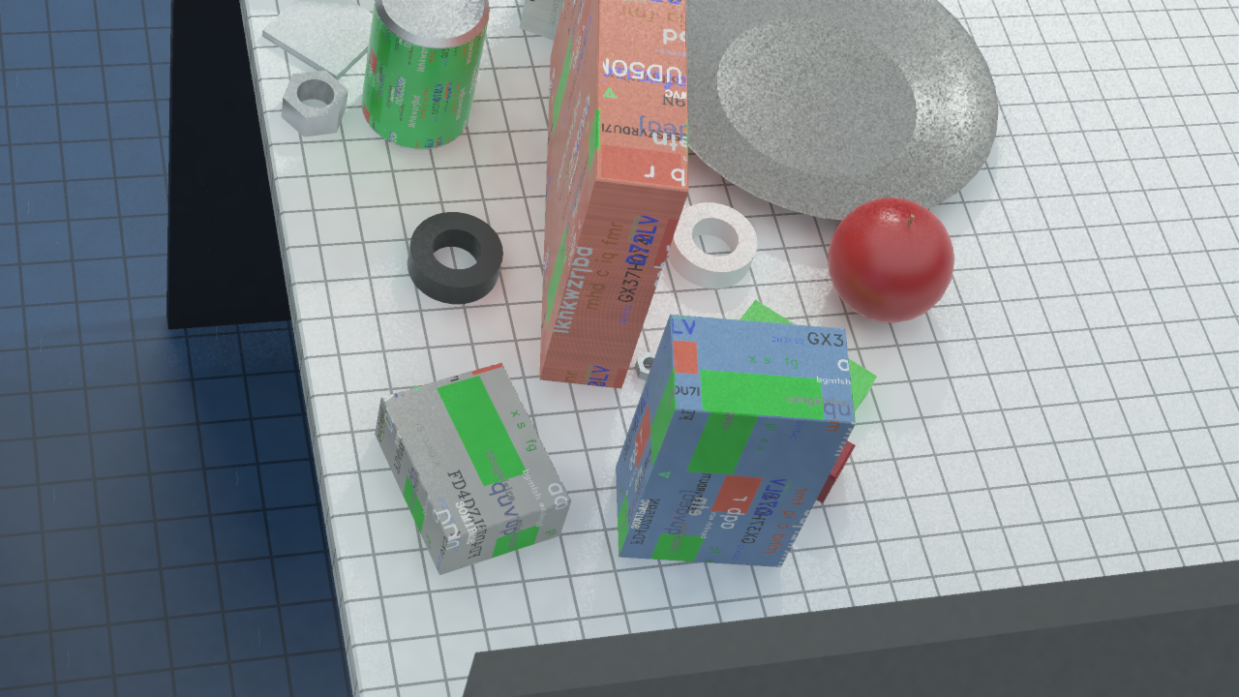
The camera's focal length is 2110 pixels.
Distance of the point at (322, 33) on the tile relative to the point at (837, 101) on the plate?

37 cm

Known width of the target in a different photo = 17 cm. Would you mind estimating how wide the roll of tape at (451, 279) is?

6 cm

